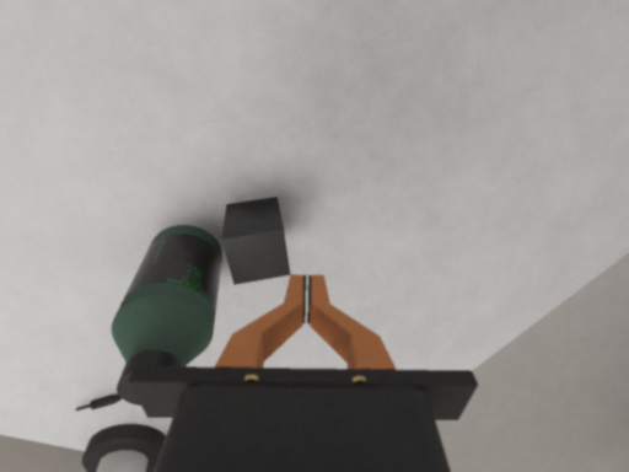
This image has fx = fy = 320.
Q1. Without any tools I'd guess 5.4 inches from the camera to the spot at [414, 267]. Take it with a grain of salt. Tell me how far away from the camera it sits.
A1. 13.3 inches from the camera.

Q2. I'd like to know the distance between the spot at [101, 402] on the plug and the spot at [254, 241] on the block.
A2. The distance is about 11 inches.

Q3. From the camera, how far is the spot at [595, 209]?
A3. The depth is 13.5 inches.

